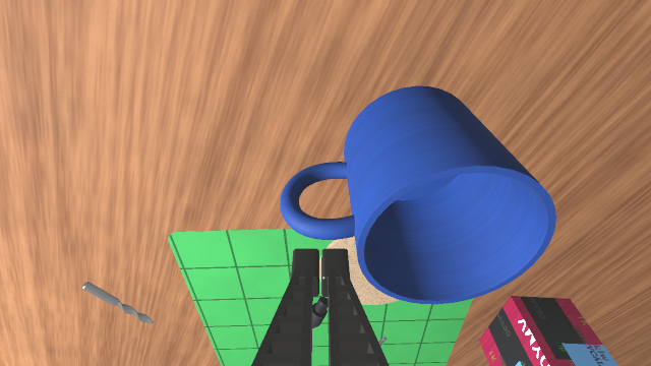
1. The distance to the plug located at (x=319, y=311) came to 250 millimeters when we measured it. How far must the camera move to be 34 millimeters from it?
That would be 216 millimeters.
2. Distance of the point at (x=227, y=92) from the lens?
159 millimeters from the camera.
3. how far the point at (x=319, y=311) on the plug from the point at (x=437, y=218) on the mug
126 millimeters
